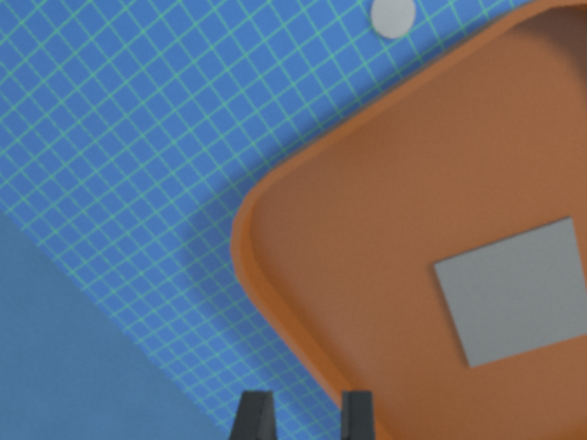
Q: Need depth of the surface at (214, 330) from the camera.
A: I'd estimate 33.8 centimeters.
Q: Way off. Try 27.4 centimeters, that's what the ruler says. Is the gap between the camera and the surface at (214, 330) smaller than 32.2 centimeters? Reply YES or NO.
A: YES
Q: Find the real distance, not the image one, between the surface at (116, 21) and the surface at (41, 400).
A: It comes to 110.4 centimeters.
